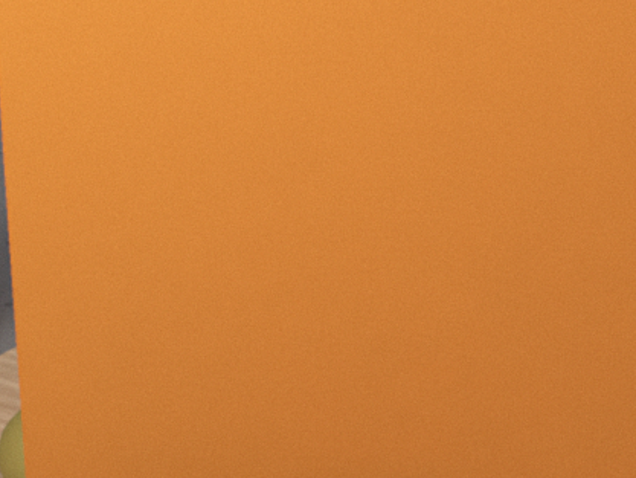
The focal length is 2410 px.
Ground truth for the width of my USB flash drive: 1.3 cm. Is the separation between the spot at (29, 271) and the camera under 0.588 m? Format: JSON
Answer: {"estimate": false}
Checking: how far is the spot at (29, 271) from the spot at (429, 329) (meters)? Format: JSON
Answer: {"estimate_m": 0.116}
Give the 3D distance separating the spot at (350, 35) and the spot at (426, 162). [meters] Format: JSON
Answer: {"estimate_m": 0.041}
